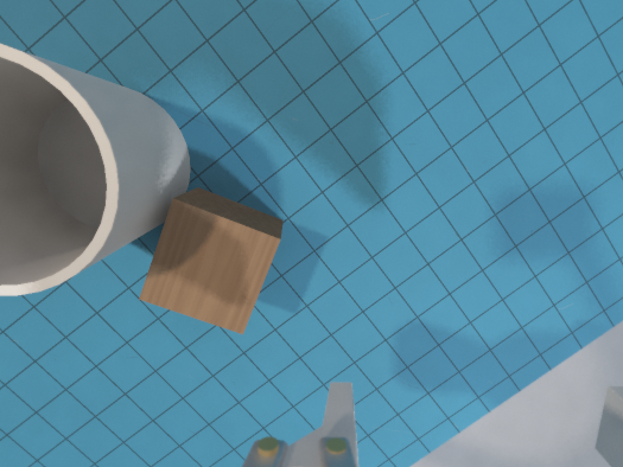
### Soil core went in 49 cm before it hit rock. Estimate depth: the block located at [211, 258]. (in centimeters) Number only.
15.7

